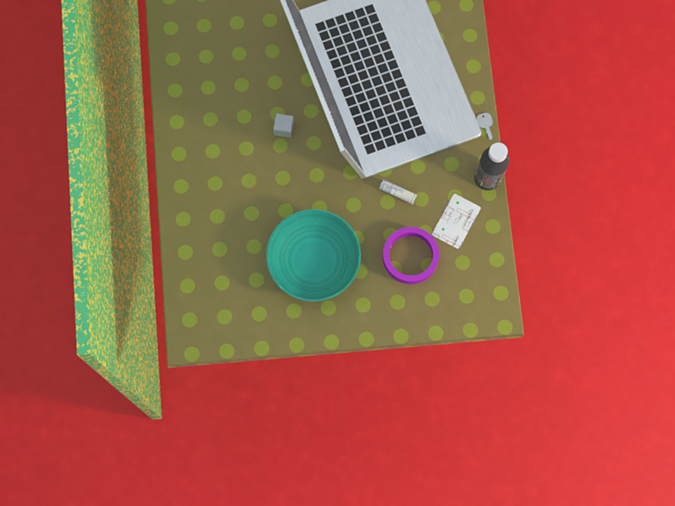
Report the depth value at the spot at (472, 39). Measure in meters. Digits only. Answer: 2.4
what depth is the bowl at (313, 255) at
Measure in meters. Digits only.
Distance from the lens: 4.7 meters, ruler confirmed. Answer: 4.7
